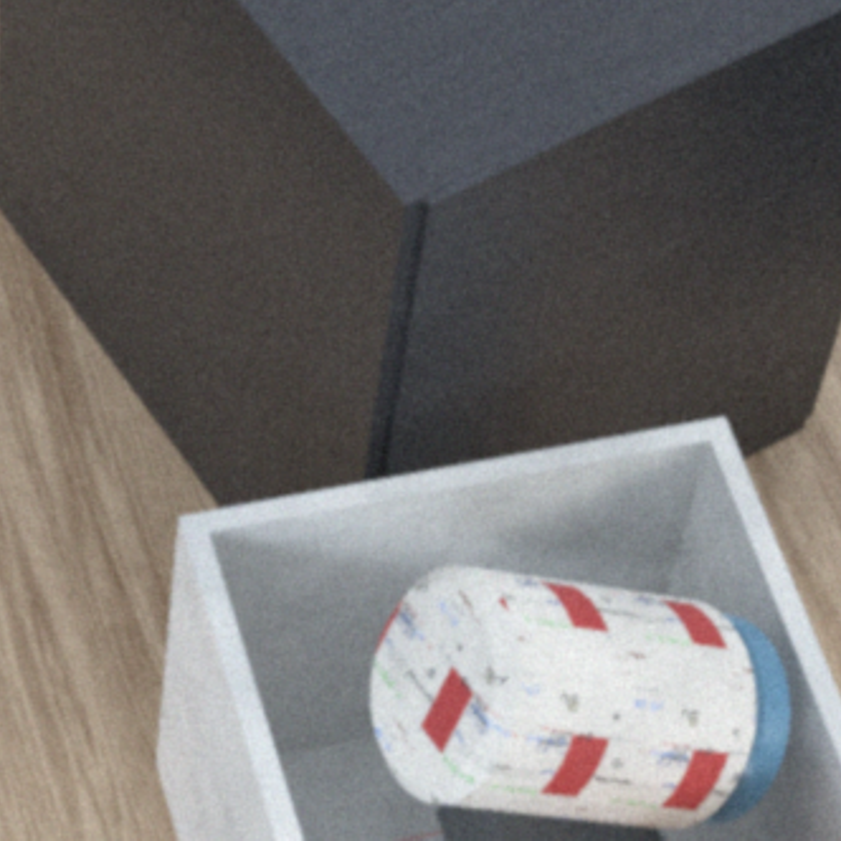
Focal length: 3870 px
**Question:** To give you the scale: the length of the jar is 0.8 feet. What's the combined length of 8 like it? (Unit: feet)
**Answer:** 6.4 feet.

